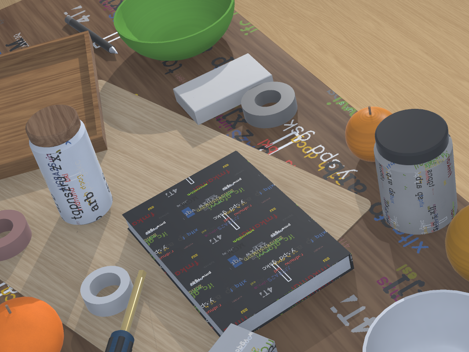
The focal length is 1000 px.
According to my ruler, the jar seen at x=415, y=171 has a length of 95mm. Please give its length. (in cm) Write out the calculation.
True span = 9.5 cm (from the question)
No estimate is needed, so the answer is 9.5 cm.
